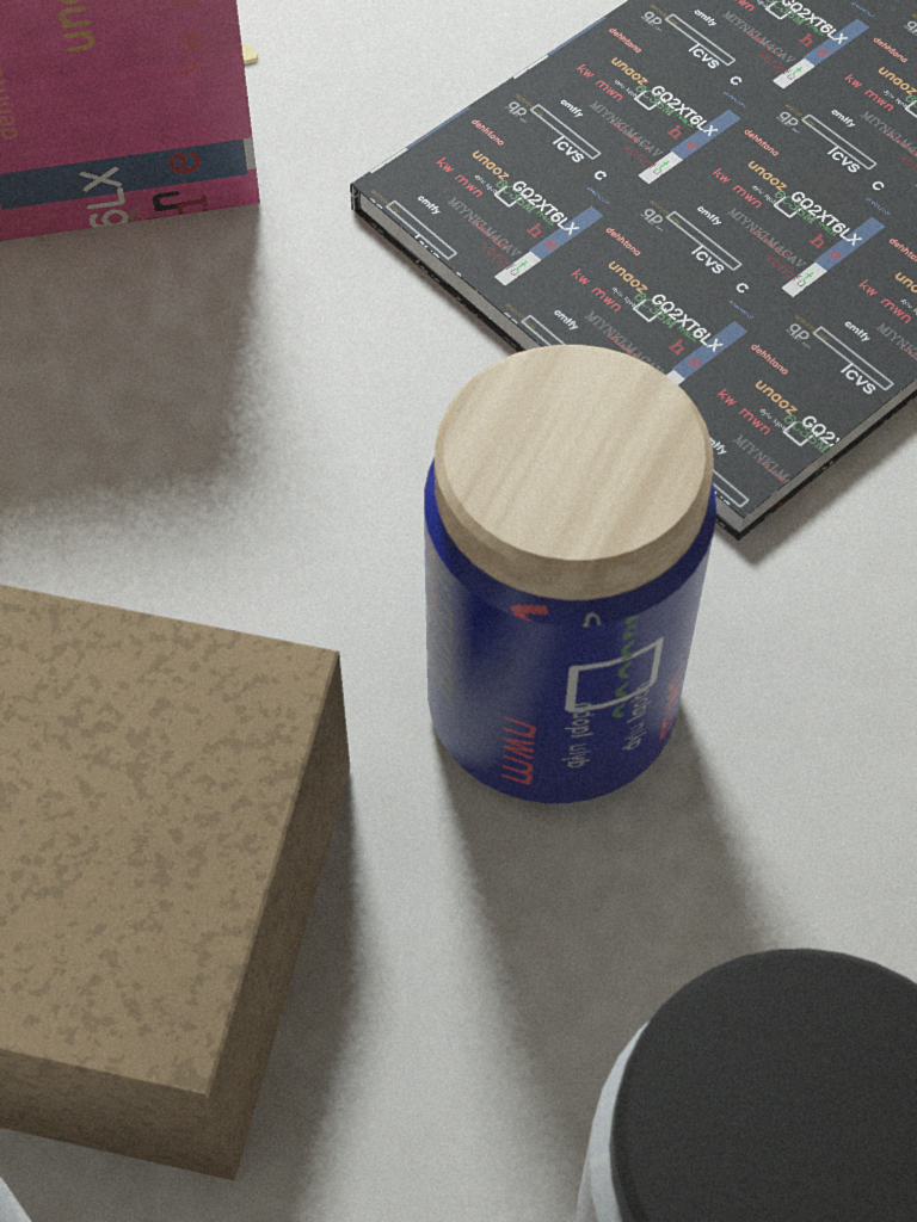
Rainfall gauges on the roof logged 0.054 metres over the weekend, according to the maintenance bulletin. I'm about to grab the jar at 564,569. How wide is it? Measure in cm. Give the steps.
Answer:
Distance from the camera ≈ 46.7 cm
Opposite edges: (425, 574), (705, 574)
Size in pixels = 705 − 425 = 280 px
Focal length ≈ 2040 px
Physical size = distance from the camera × size in pixels / focal length = 46.7 × 280 / 2040 = 6.4 cm
